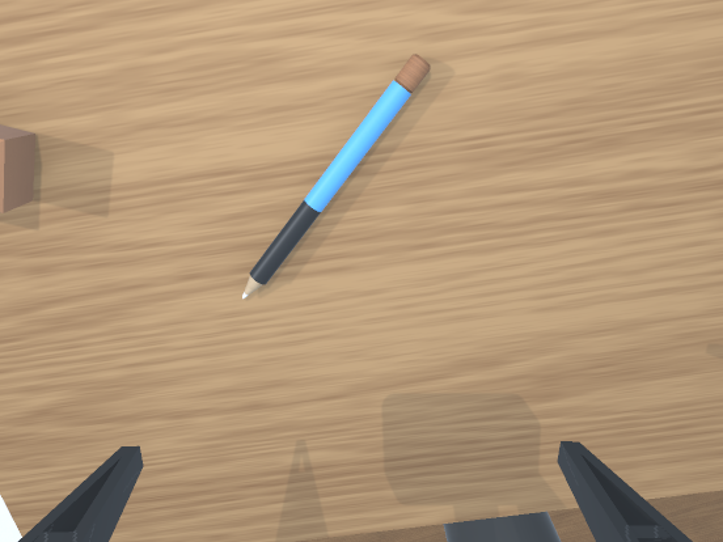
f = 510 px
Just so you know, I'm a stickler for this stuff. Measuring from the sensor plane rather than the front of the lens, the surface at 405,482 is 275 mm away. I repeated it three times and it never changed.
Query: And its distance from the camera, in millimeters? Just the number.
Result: 275
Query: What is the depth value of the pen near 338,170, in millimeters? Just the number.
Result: 203
